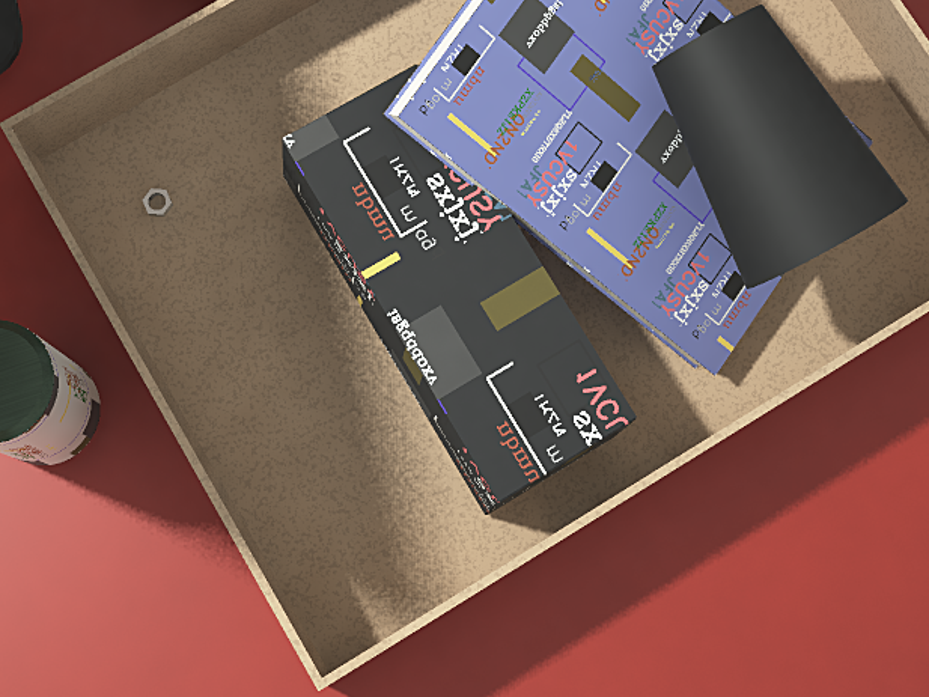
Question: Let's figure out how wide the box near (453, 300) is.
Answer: About 82 millimetres.

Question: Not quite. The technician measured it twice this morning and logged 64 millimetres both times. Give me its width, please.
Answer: 64 millimetres.

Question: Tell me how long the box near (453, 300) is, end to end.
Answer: About 154 millimetres.

